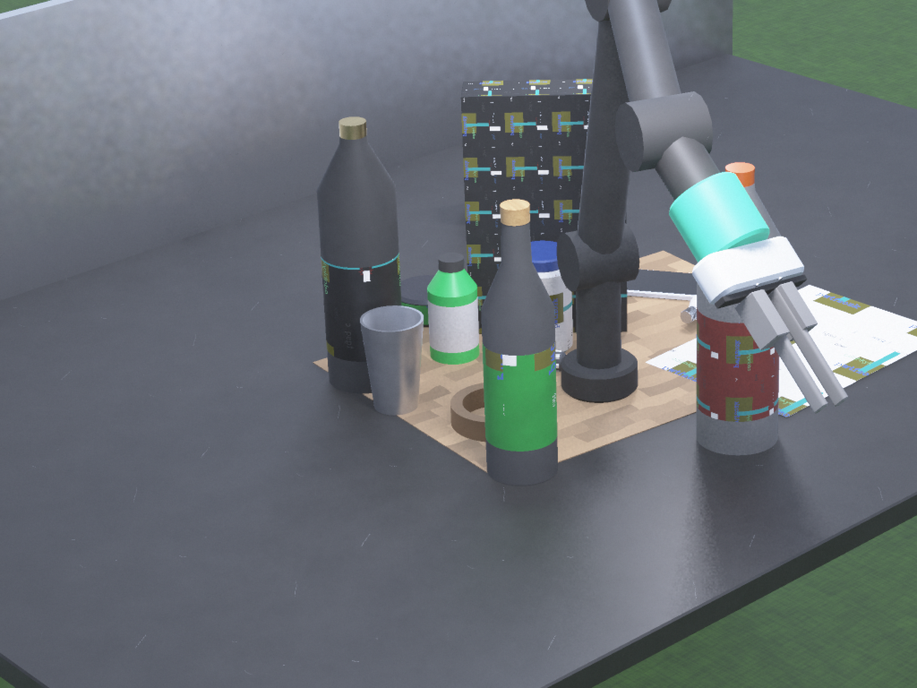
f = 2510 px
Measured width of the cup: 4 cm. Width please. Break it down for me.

Actual span = 4.0 cm (given)
There's nothing to calculate: the width is 4.0 cm.
